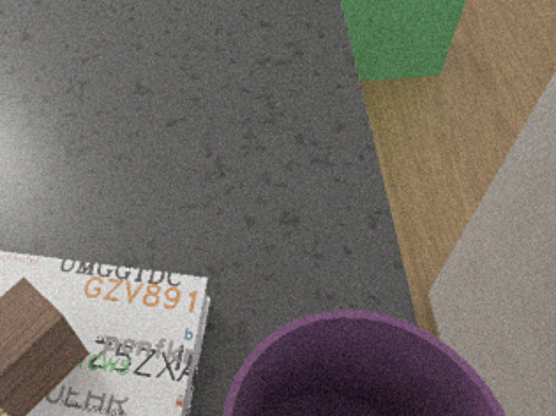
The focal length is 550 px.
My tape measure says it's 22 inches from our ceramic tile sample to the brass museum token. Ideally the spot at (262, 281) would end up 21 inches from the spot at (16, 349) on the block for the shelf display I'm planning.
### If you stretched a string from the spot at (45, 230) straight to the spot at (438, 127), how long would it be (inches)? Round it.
55 inches

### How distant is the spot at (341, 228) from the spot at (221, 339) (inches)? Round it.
4 inches

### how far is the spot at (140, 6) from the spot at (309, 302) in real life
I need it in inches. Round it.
12 inches

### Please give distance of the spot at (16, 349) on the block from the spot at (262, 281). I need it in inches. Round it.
6 inches

